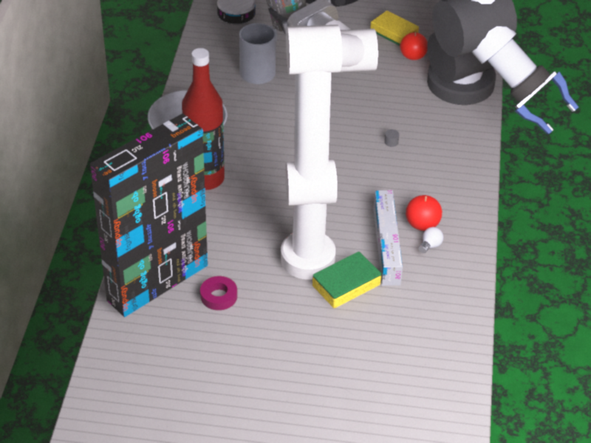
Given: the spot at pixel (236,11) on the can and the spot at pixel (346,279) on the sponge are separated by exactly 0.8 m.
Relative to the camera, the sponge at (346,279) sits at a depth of 2.3 m.
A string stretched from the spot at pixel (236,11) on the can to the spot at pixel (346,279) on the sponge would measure 0.8 m.
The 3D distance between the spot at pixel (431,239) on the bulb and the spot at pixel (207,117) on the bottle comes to 0.5 m.
